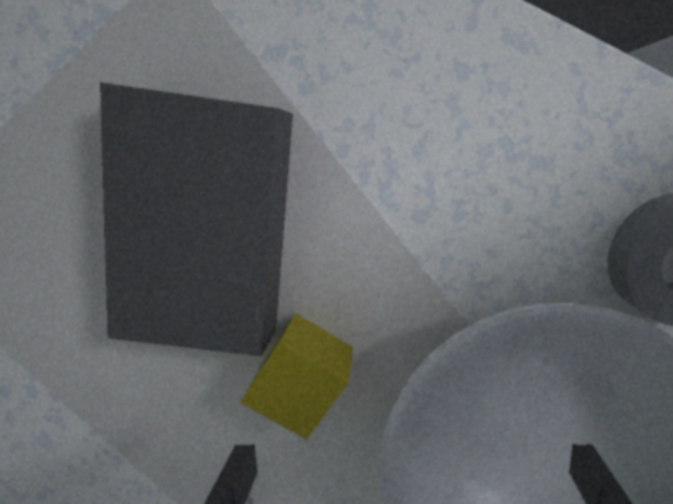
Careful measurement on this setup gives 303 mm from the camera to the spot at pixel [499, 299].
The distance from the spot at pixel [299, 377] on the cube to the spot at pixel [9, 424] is 259 mm.
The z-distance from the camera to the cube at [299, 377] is 274 mm.
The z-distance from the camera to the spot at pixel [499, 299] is 303 mm.
